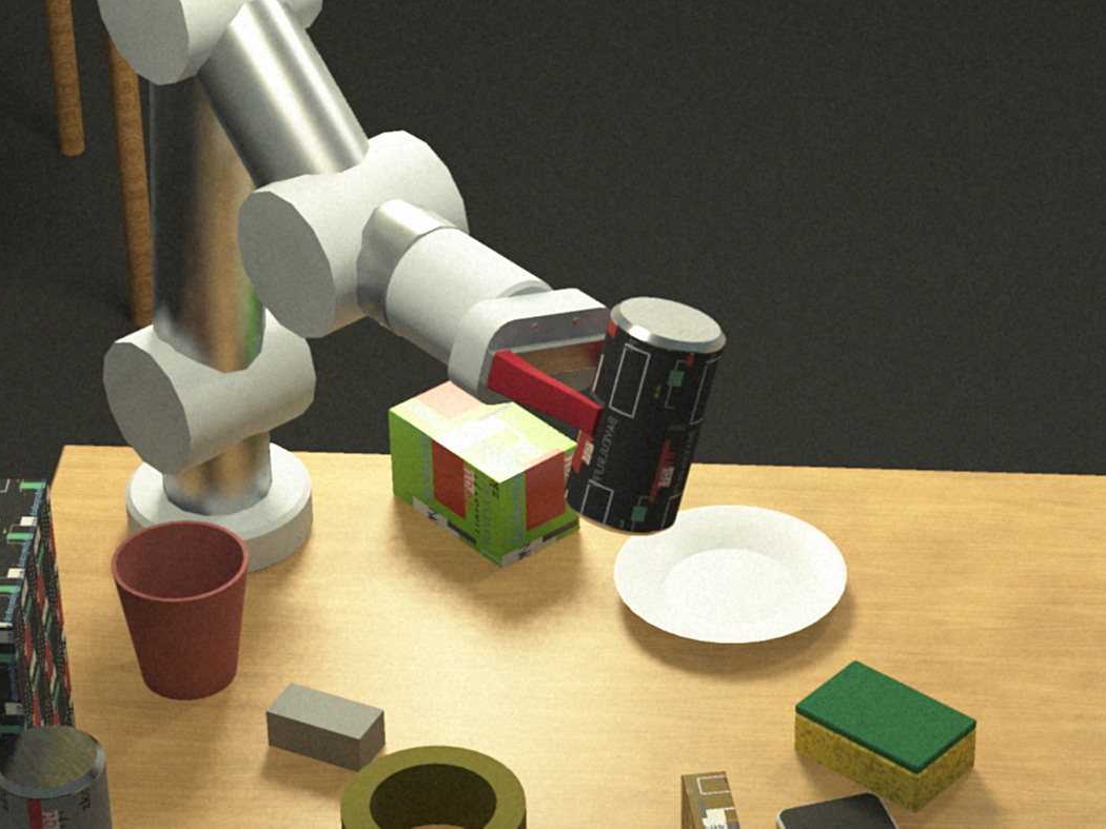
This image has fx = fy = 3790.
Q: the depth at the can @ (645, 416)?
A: 2.11 m
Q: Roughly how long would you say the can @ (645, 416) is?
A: 0.13 m
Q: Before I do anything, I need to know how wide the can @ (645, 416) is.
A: 0.06 m
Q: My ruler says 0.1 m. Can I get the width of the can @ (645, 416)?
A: 0.1 m
